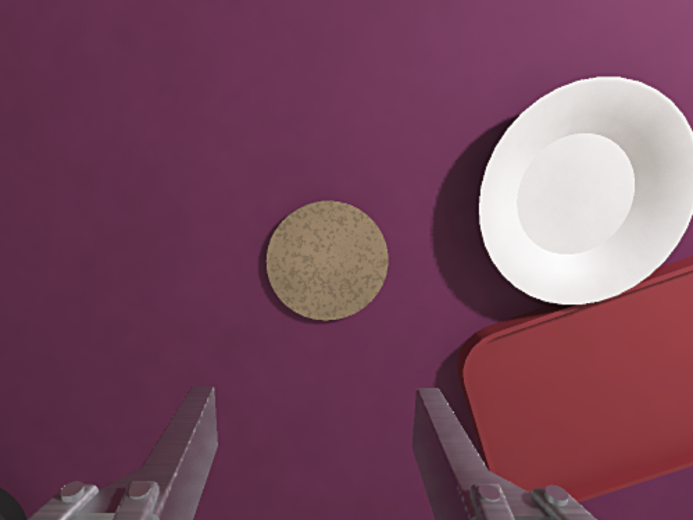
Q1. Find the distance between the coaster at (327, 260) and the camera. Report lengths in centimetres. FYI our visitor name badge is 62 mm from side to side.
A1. about 31.5 cm

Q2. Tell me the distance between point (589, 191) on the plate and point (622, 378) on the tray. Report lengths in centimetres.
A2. about 16.1 cm

